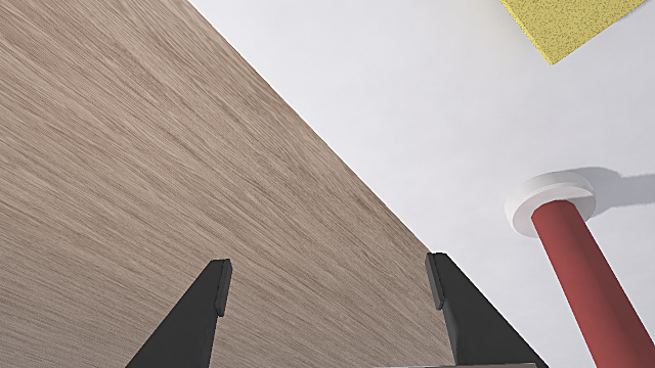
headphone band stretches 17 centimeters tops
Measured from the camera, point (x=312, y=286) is 232.2 centimeters away.
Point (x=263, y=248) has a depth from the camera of 207.9 centimeters.
